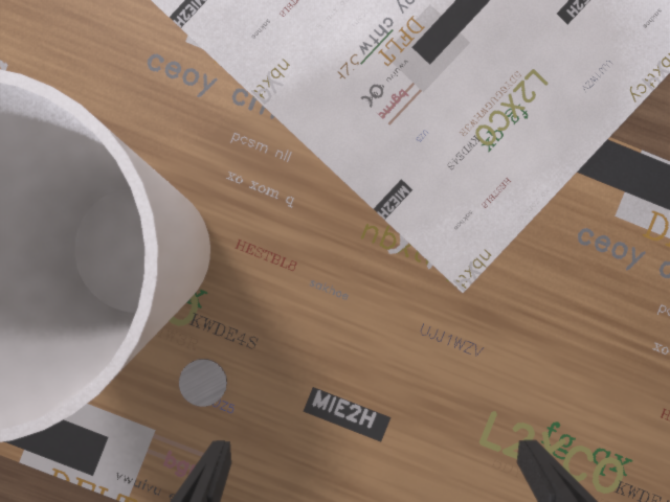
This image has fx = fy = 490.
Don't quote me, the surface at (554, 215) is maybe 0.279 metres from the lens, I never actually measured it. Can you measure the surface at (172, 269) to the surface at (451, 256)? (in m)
0.135 metres
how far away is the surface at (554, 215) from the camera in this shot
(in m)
0.228 metres
